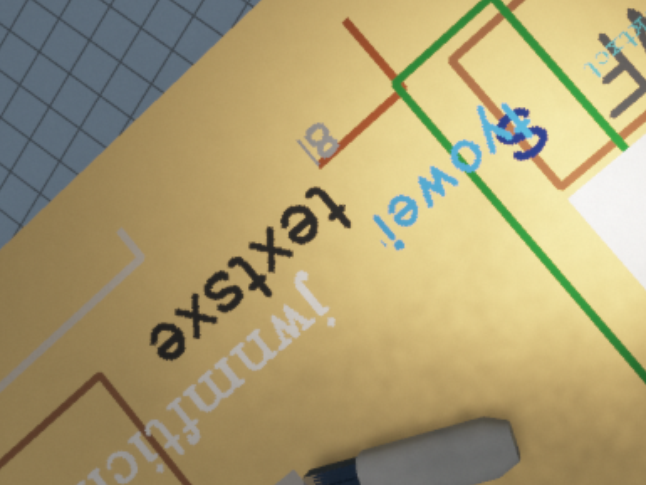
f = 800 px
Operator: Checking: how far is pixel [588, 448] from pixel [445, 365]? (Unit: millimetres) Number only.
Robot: 41
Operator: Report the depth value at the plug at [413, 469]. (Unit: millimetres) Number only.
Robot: 195
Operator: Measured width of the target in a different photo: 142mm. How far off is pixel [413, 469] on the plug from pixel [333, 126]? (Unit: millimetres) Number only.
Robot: 89
